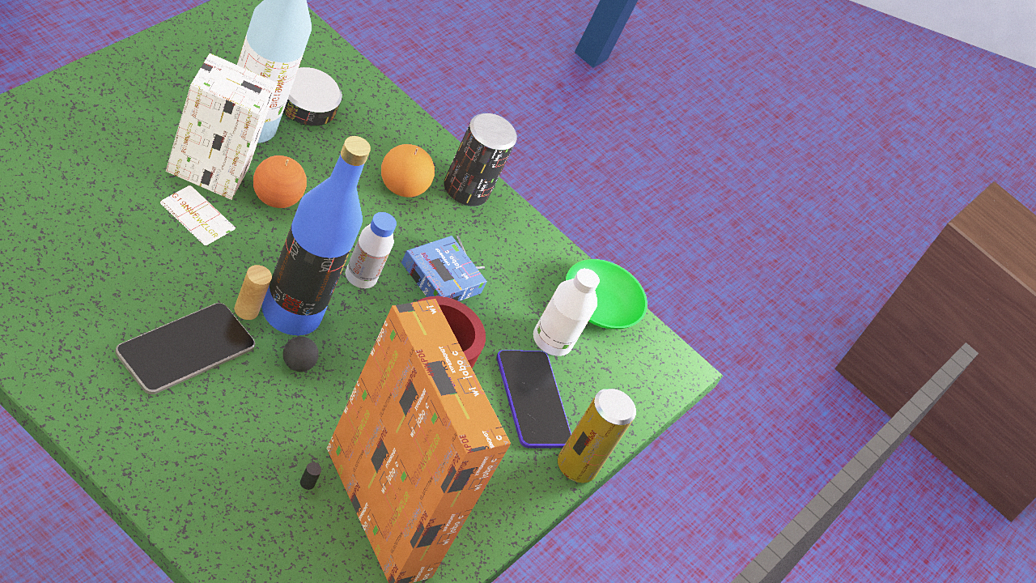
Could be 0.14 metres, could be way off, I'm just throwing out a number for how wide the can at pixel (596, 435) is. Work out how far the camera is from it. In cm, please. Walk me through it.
Physical size ≈ 5.1 cm
Edges: (578, 423), (613, 447)
Size in the image = √((613 - 578)² + (447 - 423)²) = 42 px
Focal length ≈ 1780 px
Depth = focal length × physical size / size in the image = 1780 × 5.1 / 42 = 216.1 cm
